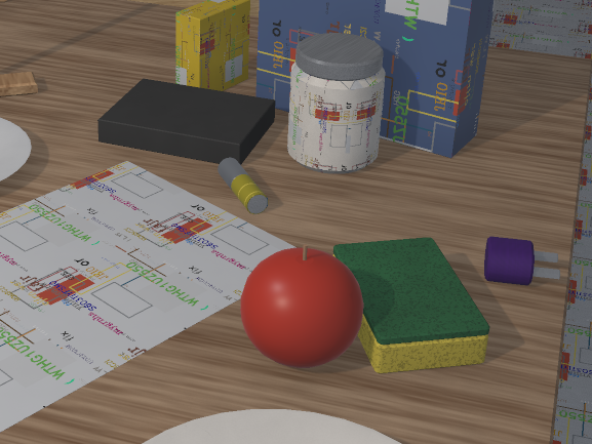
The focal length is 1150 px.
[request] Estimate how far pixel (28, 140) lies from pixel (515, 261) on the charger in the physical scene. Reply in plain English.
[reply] Somewhere around 414 mm.
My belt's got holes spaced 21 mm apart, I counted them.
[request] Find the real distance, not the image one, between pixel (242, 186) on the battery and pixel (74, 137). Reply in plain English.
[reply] About 185 mm.
